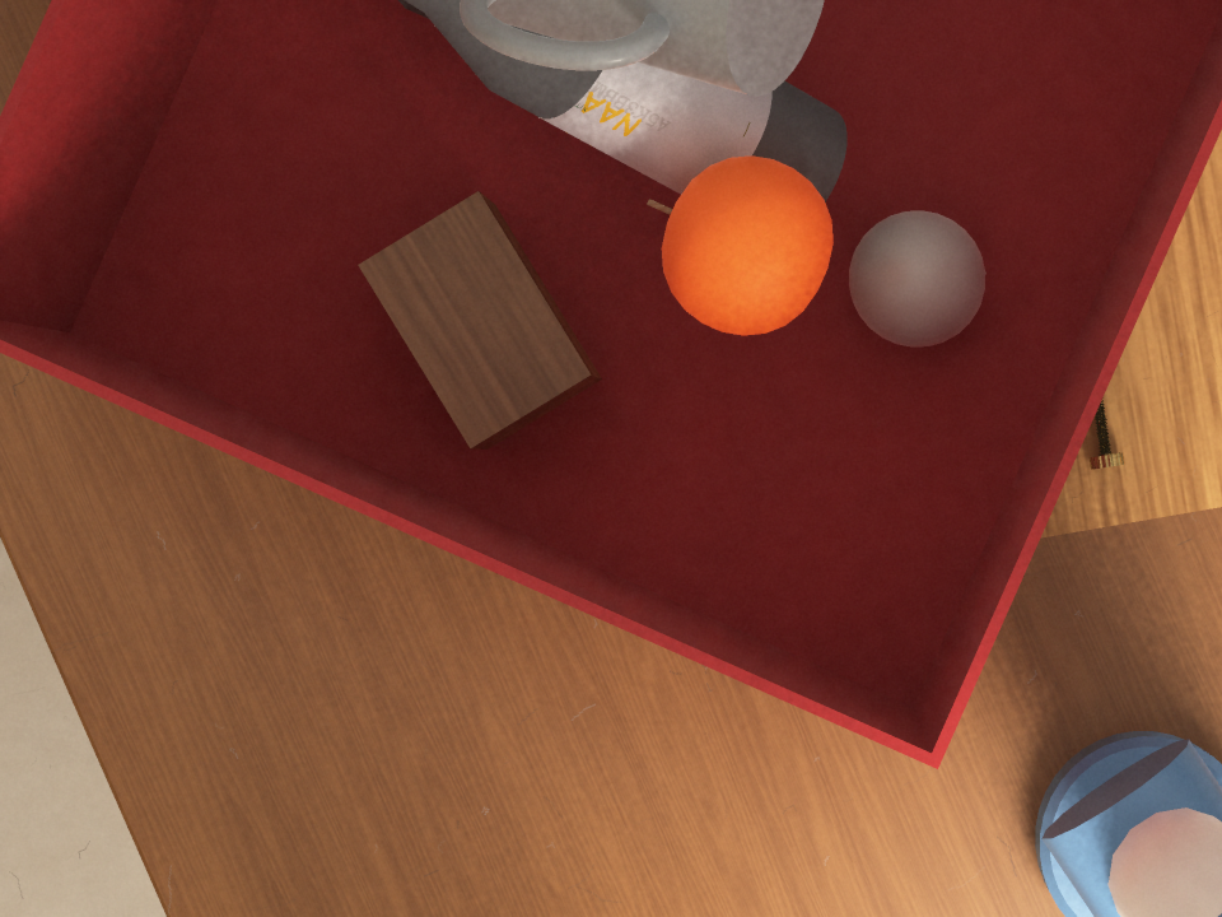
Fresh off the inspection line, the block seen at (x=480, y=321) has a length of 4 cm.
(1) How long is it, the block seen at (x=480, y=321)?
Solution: 4 cm.
